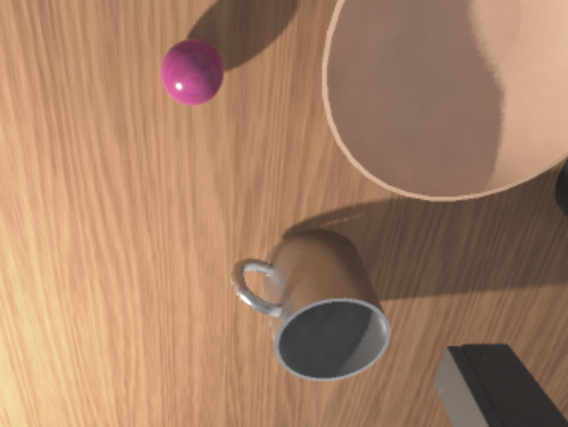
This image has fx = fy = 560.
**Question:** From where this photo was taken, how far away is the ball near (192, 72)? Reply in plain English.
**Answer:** Looks like 339 millimeters.

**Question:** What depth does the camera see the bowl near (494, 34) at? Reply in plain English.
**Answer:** 395 millimeters.

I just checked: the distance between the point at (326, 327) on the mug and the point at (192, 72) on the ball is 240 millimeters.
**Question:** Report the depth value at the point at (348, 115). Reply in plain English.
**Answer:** Depth: 376 millimeters.

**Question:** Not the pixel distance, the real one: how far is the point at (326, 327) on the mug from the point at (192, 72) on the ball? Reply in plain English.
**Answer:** Based on your figure, 240 millimeters.

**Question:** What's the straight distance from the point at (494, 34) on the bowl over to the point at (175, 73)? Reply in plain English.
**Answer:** Straight line: 204 millimeters.

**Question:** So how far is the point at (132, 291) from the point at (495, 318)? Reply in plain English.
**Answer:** Straight line: 327 millimeters.

